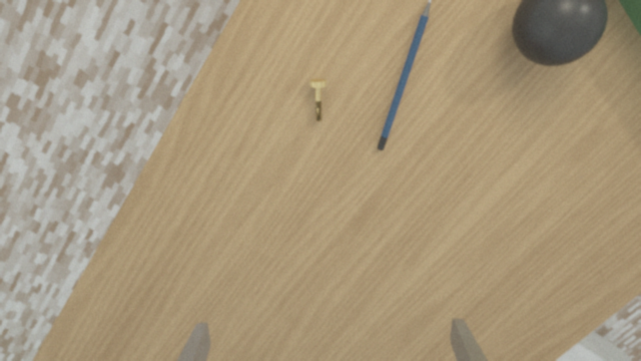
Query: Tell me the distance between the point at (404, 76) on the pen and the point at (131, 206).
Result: 11.7 inches.
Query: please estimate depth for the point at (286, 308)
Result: 19.9 inches.
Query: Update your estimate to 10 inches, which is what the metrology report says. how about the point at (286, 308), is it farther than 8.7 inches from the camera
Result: Yes.
